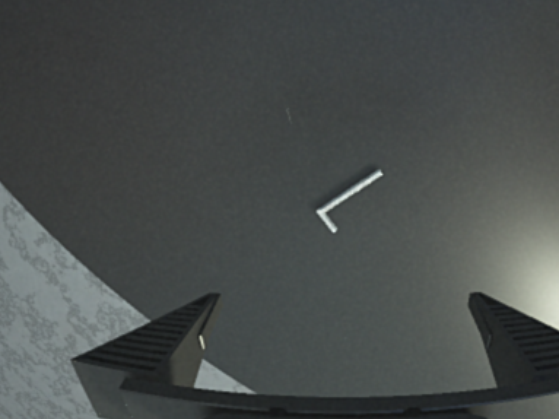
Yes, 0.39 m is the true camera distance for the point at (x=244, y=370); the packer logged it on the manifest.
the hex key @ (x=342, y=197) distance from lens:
0.297 m
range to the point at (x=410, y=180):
0.288 m
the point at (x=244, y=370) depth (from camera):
0.39 m
